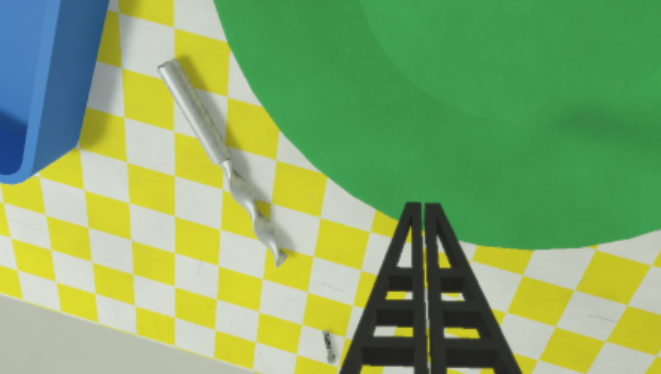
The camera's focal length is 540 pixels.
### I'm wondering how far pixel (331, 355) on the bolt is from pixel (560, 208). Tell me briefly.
Roughly 148 mm.

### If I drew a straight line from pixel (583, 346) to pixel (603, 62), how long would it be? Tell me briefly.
I get 136 mm.

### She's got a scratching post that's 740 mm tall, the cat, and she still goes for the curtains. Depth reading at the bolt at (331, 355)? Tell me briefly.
I'd say 282 mm.

